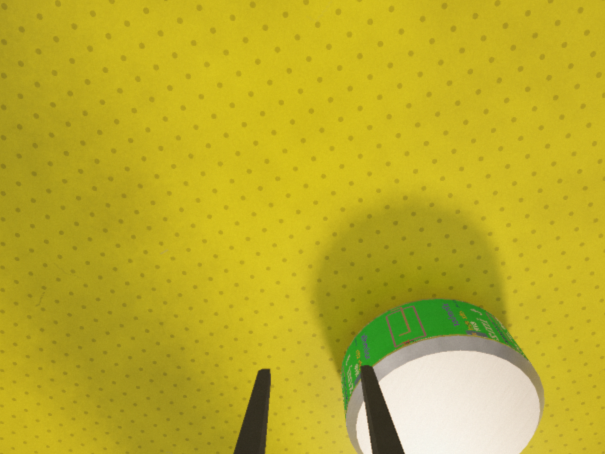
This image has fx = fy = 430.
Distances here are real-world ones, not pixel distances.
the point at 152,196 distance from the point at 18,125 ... 2.2 inches
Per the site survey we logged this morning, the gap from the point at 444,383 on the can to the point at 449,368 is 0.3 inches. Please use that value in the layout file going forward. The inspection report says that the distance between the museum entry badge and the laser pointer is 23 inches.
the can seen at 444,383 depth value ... 6.7 inches
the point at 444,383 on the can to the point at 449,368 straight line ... 0.3 inches
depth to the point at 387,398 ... 6.9 inches
